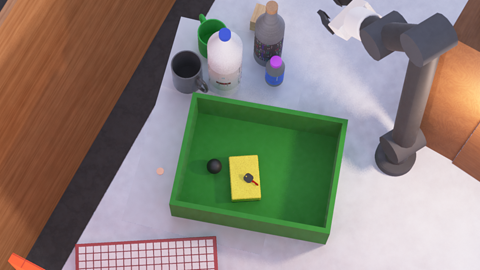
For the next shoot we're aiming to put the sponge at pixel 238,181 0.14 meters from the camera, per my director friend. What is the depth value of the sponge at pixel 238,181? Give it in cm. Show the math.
Real span ≈ 7.4 cm
Edges: (230, 179), (259, 177)
Span in the image = √((259 − 230)² + (179 − 177)²) = 29 px
Focal length ≈ 1050 px
Distance = focal length × real span / span in the image = 1050 × 7.4 / 29 = 267.9 cm
